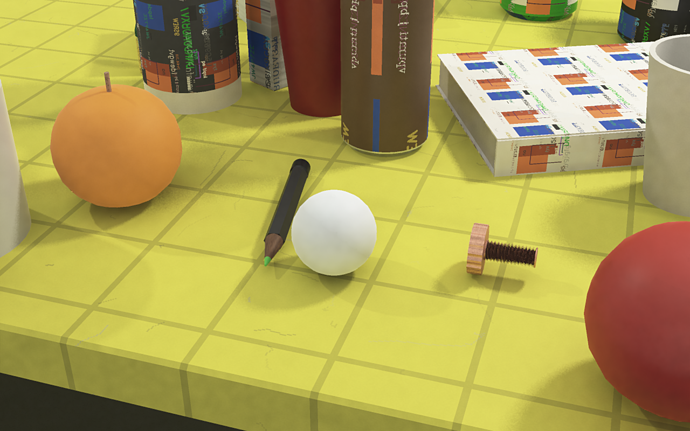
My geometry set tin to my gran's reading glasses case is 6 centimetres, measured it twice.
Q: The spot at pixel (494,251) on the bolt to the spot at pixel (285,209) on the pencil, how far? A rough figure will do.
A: 11 centimetres
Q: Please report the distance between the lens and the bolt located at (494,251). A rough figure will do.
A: 40 centimetres
